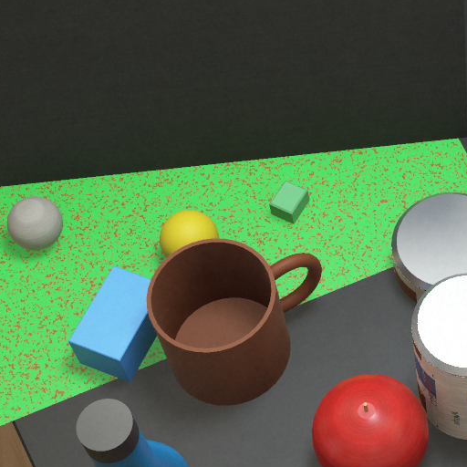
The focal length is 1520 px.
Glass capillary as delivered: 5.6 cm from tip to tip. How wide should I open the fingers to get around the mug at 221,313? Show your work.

Depth ≈ 102.7 cm
Edge pixels: (147, 309), (288, 333)
Span in the image = √((288 − 147)² + (333 − 309)²) = 143 px
Real span = depth × span in the image ÷ focal length = 102.7 × 143 ÷ 1520 = 9.7 cm
